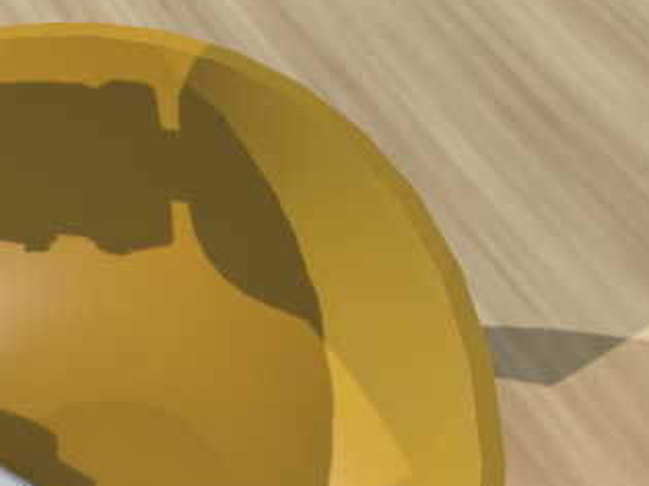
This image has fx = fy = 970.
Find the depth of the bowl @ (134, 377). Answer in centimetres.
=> Estimated at 20cm.
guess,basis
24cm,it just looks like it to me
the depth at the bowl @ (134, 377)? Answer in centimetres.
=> That's 20cm.
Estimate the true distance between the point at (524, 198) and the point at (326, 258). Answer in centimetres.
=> It comes to 5.7cm.
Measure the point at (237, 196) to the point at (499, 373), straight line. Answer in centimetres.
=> Looks like 6.2cm.
